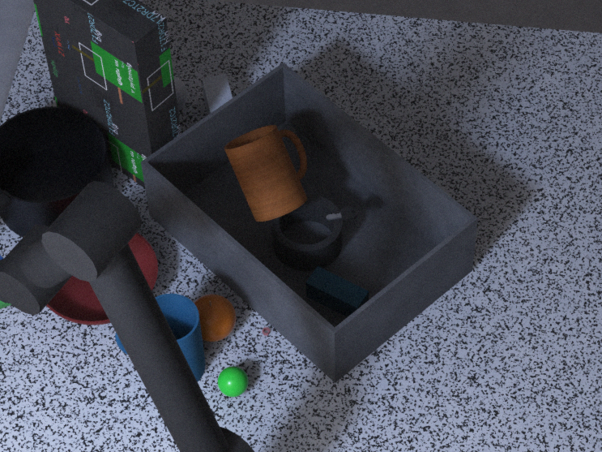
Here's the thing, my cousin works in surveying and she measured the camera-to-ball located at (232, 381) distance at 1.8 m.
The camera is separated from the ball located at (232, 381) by 1.8 m.
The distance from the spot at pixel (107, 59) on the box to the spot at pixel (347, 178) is 0.34 m.
